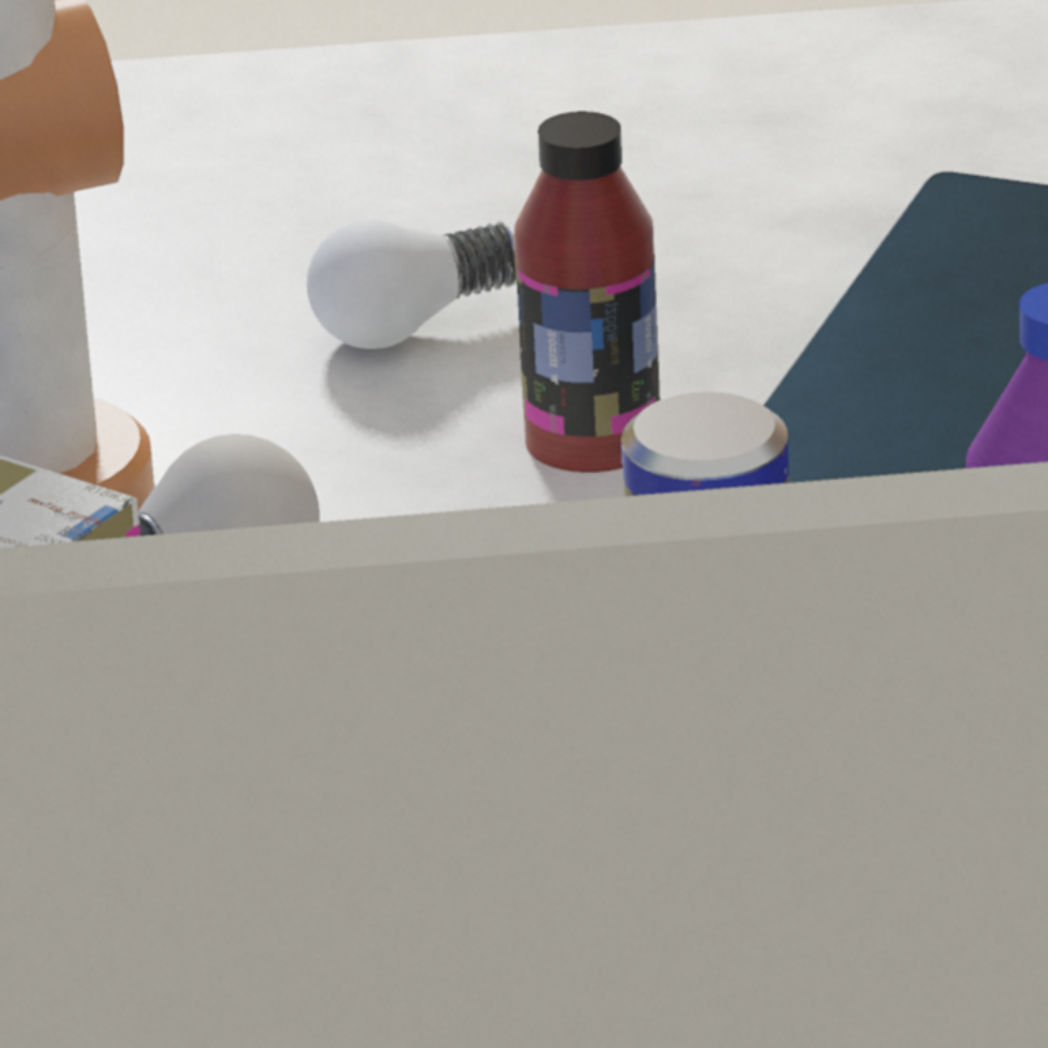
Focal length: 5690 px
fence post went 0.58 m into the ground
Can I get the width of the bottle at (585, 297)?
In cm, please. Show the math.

Distance from the camera ≈ 203.5 cm
Opposite edges: (516, 294), (655, 288)
Size in pixels = √((655 − 516)² + (294 − 288)²) = 139 px
Actual size = distance from the camera × size in pixels ÷ focal length = 203.5 × 139 ÷ 5690 = 5.0 cm
